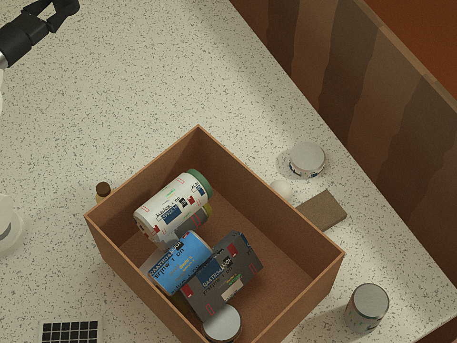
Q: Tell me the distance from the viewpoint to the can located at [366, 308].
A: ~1.26 metres
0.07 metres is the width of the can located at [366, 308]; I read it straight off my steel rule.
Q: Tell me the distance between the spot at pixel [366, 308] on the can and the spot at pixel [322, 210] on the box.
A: ~0.27 metres
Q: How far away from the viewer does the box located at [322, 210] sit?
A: ~1.46 metres
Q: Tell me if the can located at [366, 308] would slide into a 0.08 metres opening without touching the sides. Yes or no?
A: yes
